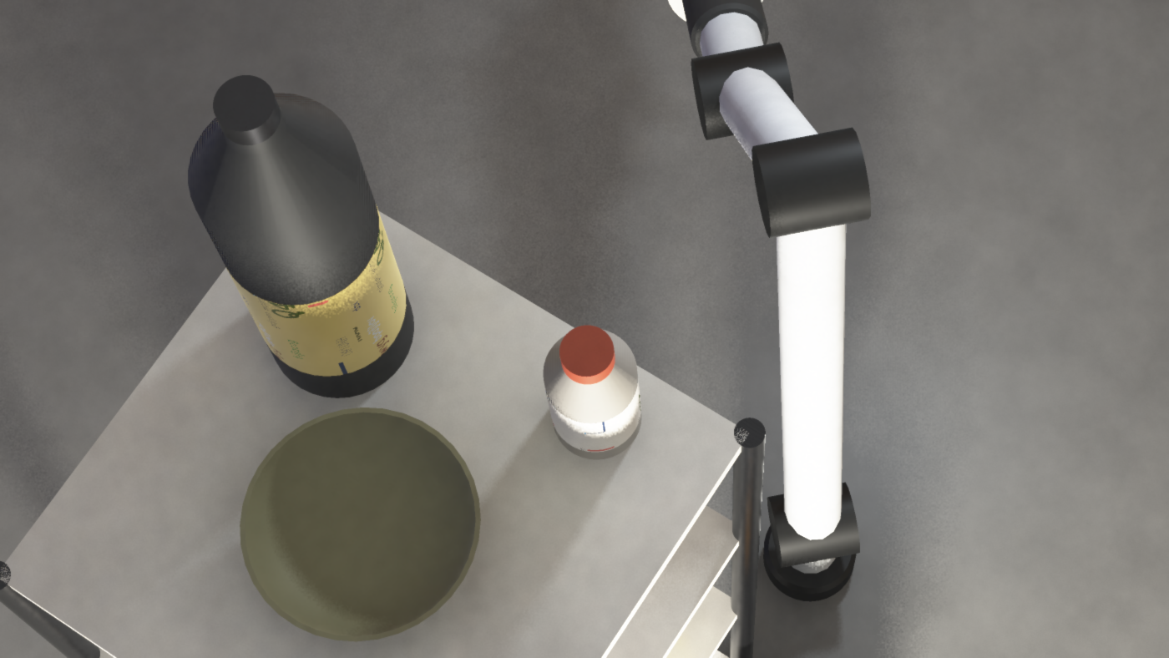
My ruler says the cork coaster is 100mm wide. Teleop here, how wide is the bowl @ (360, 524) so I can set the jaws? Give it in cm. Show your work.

Depth ≈ 133.6 cm
Edges: (251, 578), (468, 470)
Apparent size = √((468 − 251)² + (578 − 470)²) = 242 px
Focal length ≈ 2350 px
Actual size = depth × apparent size / focal length = 133.6 × 242 / 2350 = 13.8 cm
